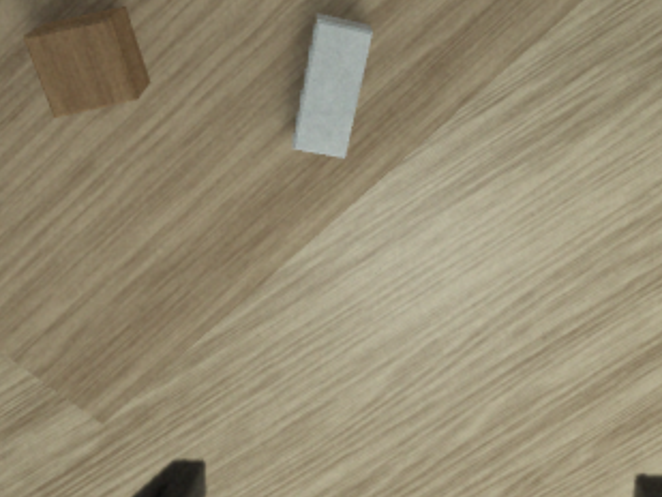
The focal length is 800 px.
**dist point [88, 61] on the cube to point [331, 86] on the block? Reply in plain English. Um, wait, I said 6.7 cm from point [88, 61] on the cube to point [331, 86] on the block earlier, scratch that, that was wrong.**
Just about 10.9 cm.

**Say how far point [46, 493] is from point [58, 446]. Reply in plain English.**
About 3.5 cm, straight-line.

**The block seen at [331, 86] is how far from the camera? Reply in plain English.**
About 38.9 cm.

